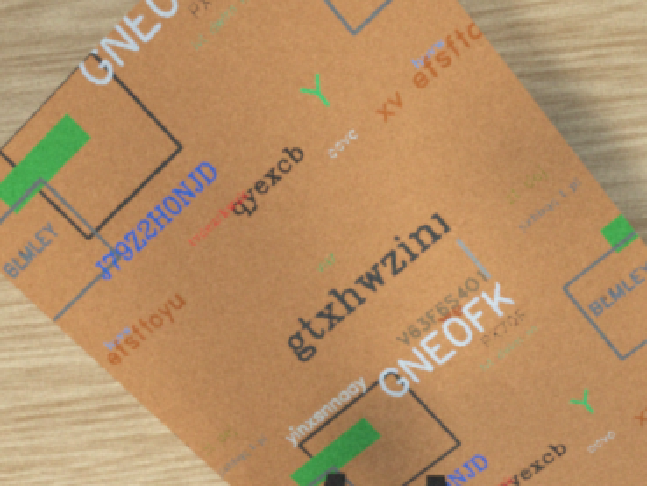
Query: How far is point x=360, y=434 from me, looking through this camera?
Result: 17.4cm.
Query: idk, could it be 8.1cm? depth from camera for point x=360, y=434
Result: 17.4cm.
